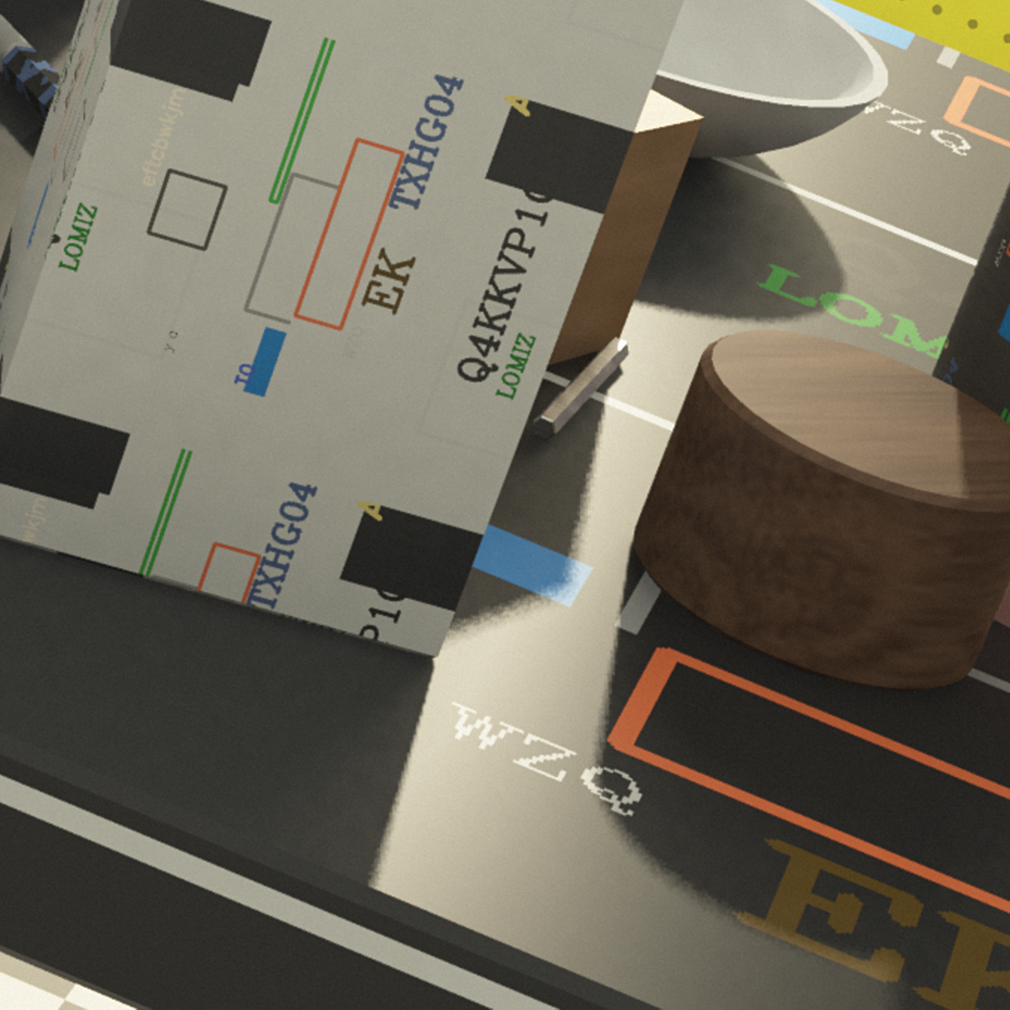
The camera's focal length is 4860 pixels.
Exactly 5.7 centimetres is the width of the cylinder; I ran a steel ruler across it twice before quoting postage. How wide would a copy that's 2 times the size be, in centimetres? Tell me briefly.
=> Going by the figure you gave, it's 11.4 cm.
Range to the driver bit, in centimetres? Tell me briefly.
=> The depth is 80.9 cm.
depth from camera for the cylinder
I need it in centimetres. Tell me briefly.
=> It's 73.2 cm away.
